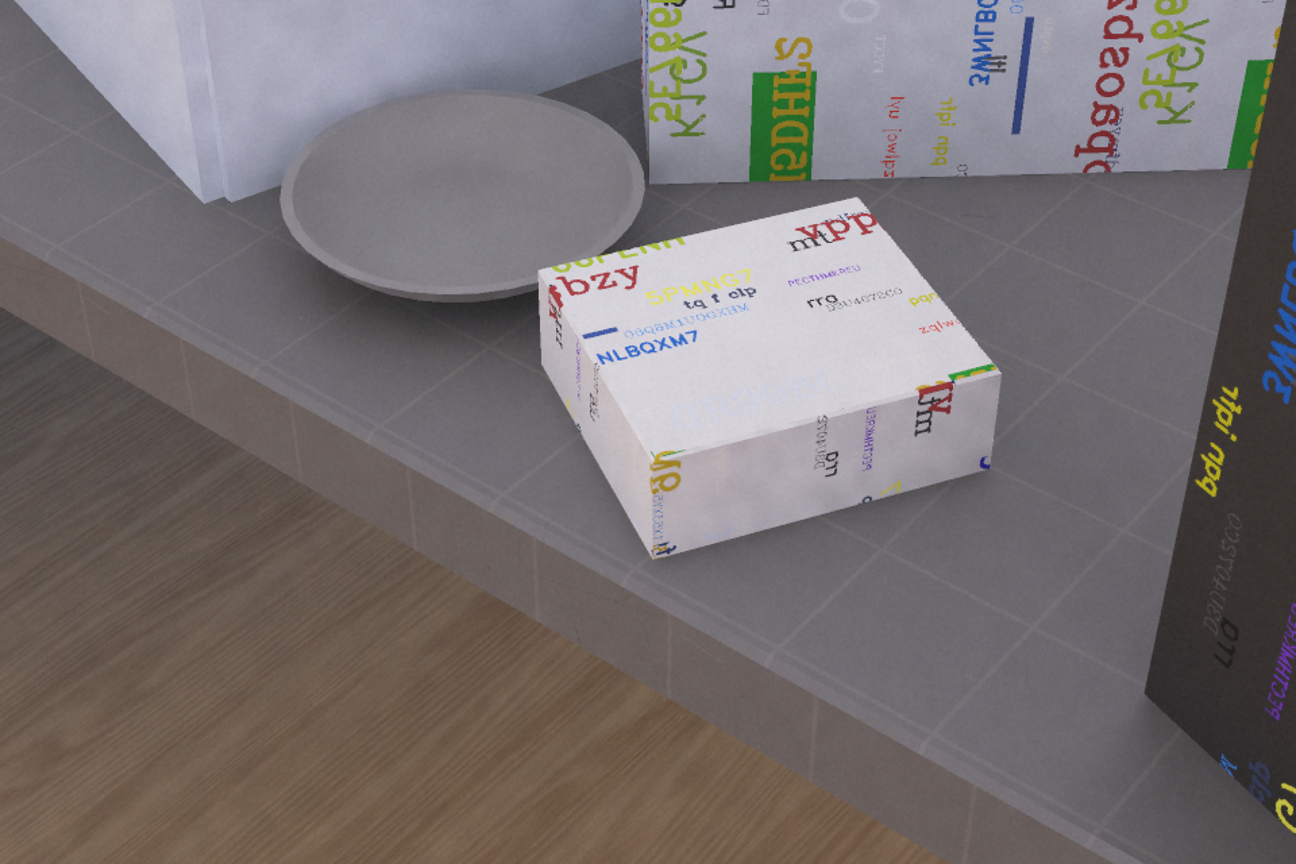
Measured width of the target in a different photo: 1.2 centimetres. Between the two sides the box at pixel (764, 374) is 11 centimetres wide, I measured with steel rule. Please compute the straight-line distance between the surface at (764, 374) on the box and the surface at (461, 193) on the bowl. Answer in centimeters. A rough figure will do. 16
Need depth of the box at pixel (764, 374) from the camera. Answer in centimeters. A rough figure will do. 60
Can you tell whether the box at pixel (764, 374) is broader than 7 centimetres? Yes.
